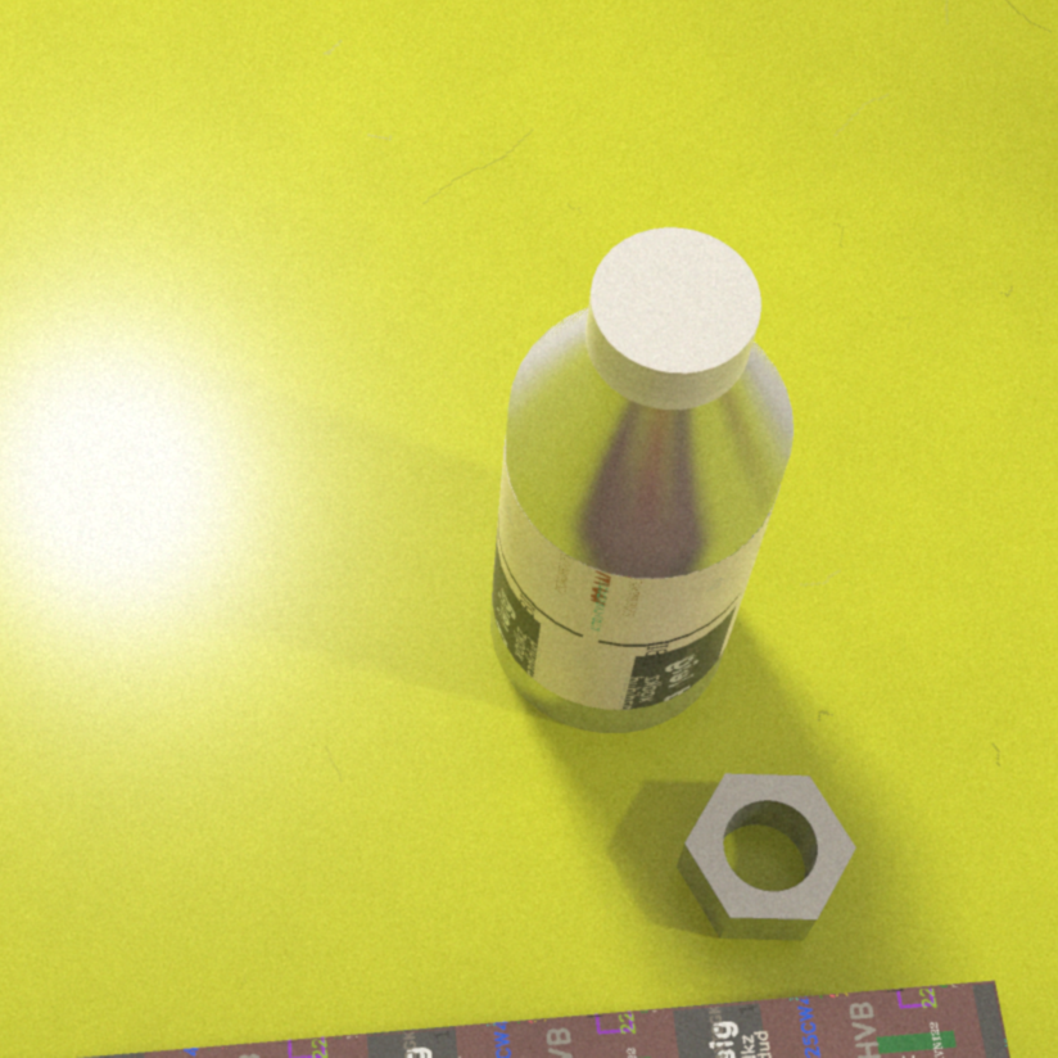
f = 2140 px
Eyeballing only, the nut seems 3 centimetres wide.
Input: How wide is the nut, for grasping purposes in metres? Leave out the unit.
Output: 0.032
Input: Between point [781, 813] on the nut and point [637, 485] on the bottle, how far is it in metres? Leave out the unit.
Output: 0.111
